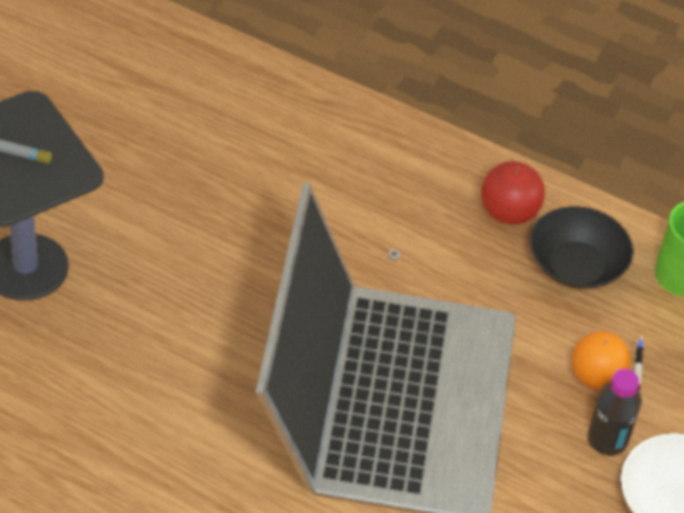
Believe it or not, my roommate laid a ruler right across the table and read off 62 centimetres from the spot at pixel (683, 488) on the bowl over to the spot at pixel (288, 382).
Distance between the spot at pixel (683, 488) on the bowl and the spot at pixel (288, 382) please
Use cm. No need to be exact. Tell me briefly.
Using the given value, 62 centimetres.
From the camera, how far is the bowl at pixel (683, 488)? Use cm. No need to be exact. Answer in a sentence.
The depth is 296 centimetres.
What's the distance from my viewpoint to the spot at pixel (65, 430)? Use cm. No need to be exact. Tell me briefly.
Depth: 295 centimetres.
